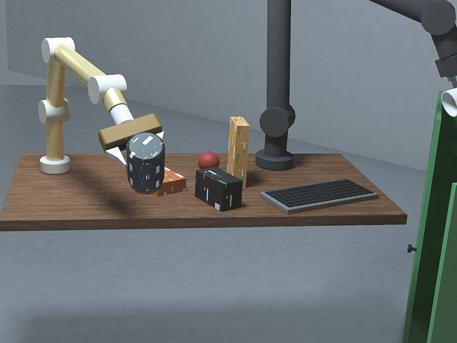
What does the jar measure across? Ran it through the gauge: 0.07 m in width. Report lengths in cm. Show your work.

Actual span ≈ 7.0 cm, as given
Answer: 7.0 cm
